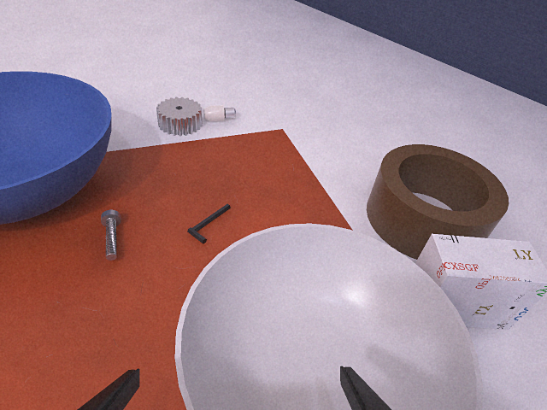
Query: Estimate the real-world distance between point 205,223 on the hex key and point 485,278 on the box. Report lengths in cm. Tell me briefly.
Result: Around 21.2cm, point to point.
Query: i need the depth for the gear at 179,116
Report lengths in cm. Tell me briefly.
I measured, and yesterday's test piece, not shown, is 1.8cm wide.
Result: Close to 41.2cm.
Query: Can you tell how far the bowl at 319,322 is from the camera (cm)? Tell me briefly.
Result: Depth: 26.8cm.
